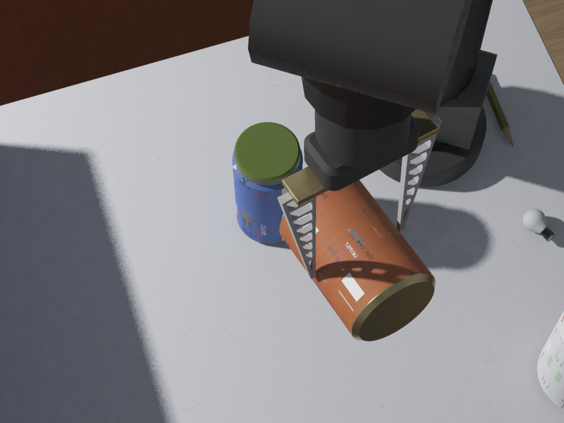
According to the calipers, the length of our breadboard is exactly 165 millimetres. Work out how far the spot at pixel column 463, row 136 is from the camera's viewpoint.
~1296 millimetres
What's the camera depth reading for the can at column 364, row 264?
~931 millimetres
